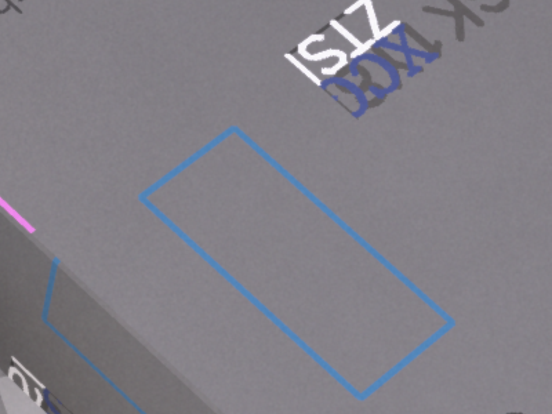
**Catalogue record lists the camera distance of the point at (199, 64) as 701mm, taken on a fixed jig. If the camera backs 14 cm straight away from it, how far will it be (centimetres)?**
84.1 cm

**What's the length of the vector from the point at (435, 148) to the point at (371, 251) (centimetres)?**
3 cm

